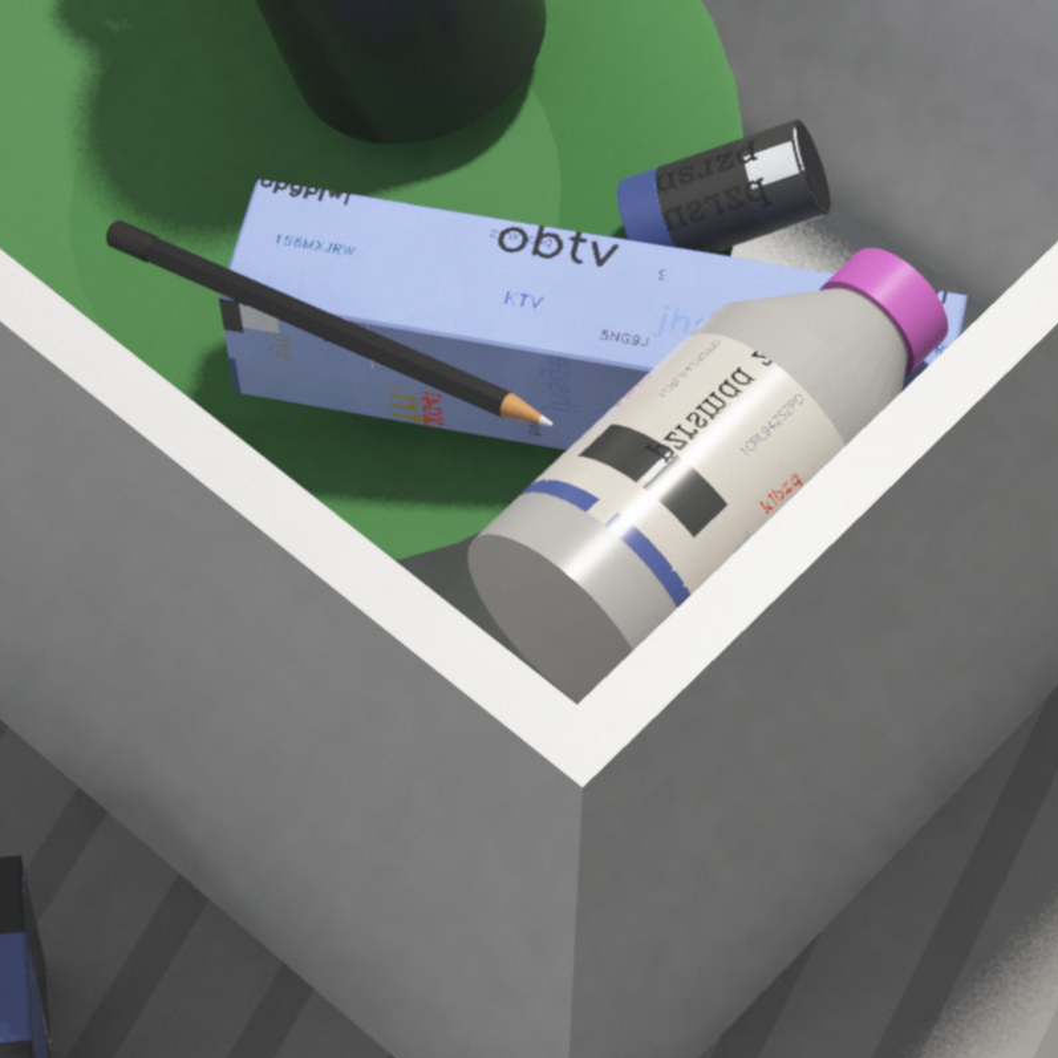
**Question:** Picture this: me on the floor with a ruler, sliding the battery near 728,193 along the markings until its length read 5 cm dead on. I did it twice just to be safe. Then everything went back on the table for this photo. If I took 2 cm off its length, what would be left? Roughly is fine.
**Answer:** 3 cm

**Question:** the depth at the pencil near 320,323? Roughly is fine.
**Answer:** Roughly 87 cm

